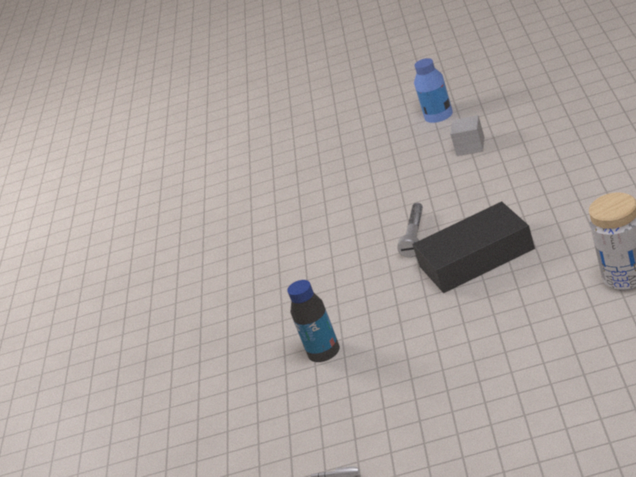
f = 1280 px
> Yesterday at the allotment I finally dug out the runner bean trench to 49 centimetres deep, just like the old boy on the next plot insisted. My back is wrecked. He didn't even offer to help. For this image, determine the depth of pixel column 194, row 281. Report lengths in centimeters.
185 centimetres.
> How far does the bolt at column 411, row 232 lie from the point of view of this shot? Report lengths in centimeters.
174 centimetres.
